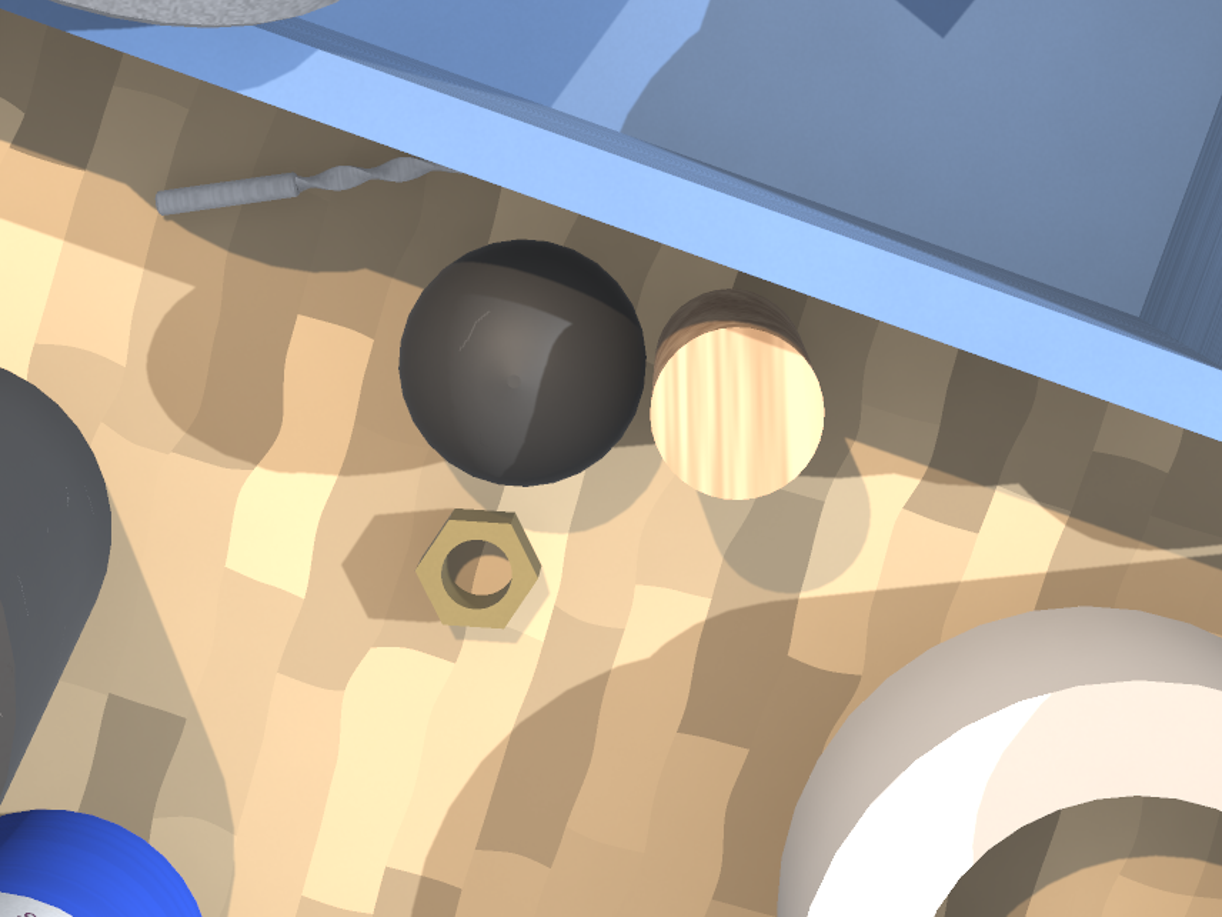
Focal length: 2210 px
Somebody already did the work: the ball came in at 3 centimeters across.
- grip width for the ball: 3 centimeters
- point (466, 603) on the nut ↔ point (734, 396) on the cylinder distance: 6 centimeters
